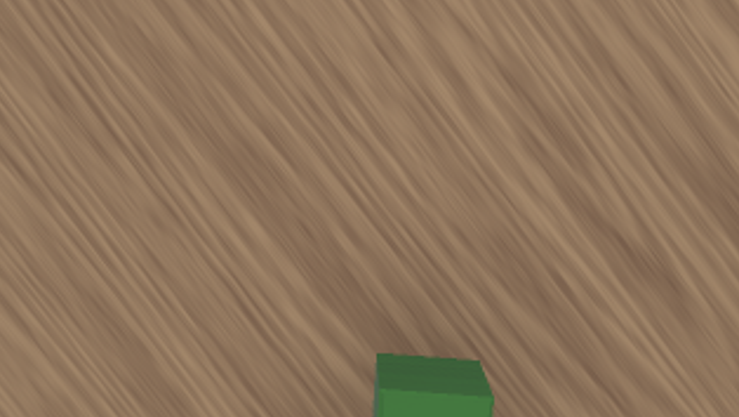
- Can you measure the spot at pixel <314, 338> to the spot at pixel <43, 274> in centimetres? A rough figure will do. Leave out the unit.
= 8
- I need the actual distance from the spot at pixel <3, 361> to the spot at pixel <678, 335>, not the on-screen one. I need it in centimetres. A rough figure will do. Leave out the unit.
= 19
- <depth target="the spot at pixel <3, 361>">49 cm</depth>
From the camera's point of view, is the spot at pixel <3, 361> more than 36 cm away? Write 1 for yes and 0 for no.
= 1
